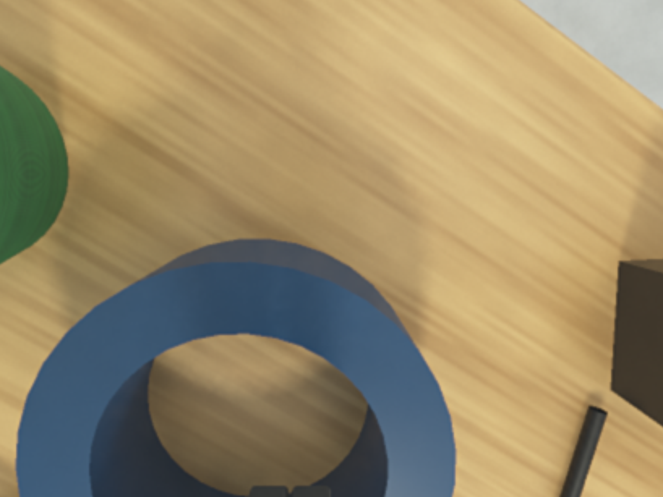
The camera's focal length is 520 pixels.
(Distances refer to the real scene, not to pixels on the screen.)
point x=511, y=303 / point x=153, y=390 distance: 0.13 m
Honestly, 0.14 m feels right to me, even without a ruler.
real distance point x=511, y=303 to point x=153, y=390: 0.13 m
